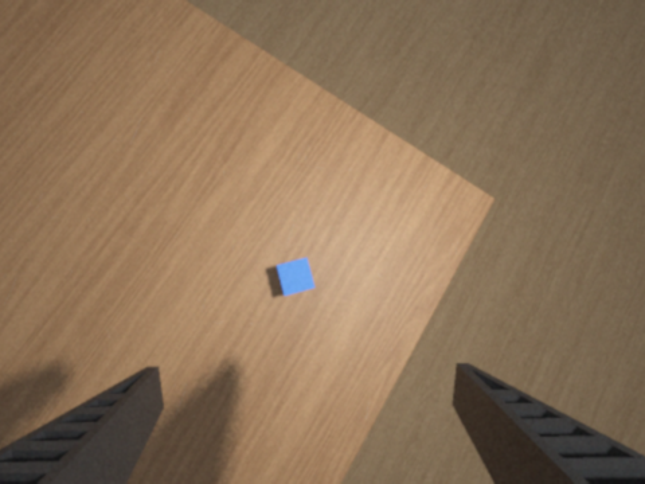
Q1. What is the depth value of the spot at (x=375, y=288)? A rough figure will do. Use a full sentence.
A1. In camera coordinates, the spot at (x=375, y=288) has a depth of 15 inches.

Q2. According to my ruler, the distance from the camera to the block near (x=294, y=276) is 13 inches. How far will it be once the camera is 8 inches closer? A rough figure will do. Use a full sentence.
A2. That comes to 5 inches.

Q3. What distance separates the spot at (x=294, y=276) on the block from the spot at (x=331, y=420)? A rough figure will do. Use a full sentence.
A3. In the real scene, the spot at (x=294, y=276) on the block and the spot at (x=331, y=420) are separated by 6 inches, point to point.

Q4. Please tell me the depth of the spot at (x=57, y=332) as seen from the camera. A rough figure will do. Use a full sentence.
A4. Seen from the camera, the spot at (x=57, y=332) lies at a depth of 12 inches.

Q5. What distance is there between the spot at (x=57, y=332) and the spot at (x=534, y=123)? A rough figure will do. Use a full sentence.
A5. The spot at (x=57, y=332) and the spot at (x=534, y=123) are 66 inches apart.

